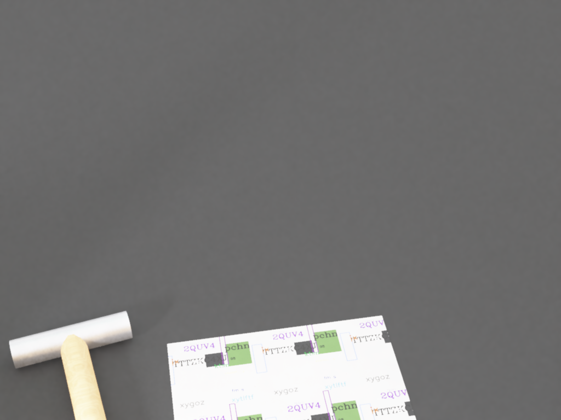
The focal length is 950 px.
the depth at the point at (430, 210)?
About 104.1 cm.

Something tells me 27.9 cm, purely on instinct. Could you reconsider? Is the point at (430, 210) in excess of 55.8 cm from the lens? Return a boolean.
true

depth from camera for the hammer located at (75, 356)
It's about 85.8 cm away.

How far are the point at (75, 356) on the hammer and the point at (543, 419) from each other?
About 42.2 cm apart.

